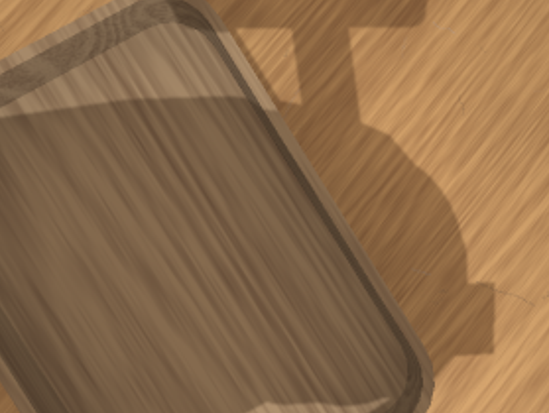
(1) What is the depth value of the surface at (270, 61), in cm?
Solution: about 20.1cm
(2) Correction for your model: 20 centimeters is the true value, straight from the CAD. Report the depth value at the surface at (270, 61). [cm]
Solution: 20cm
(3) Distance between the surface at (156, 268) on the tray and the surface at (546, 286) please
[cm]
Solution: about 15.8cm
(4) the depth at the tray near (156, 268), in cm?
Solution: about 18.5cm
